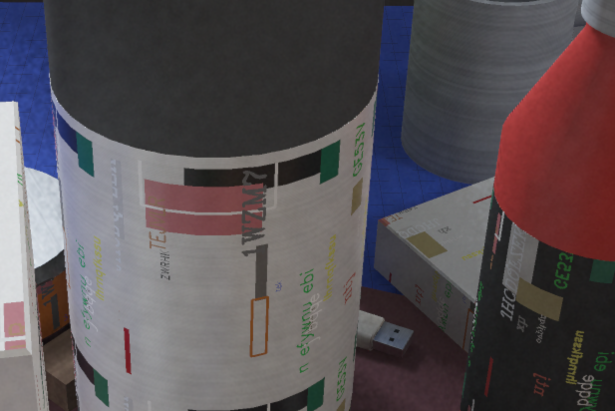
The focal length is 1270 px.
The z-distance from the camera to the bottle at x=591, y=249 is 0.356 m.
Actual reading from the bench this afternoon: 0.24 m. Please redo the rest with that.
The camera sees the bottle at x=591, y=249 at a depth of 0.24 m.
